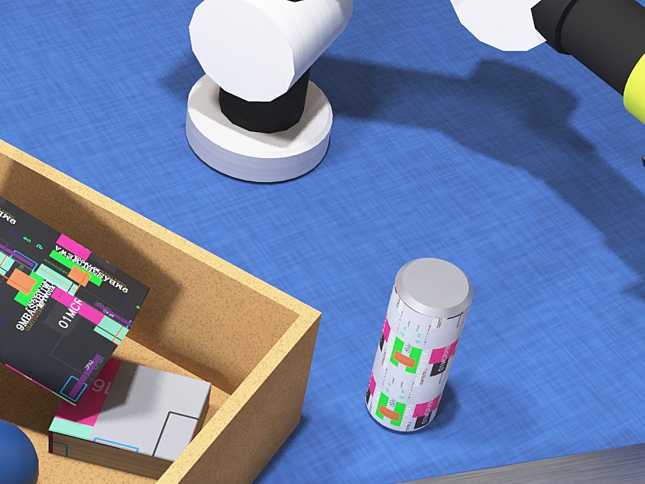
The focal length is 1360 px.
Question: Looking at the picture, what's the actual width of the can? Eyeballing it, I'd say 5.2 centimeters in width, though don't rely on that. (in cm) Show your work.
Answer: Distance: about 92.4 cm
Opposite edges: (381, 333), (453, 356)
Size in the image = sqrt((453 - 381)^2 + (356 - 333)^2) = 76 px
True size = distance * size in the image / focal length = 92.4 * 76 / 1360 = 5.2 cm
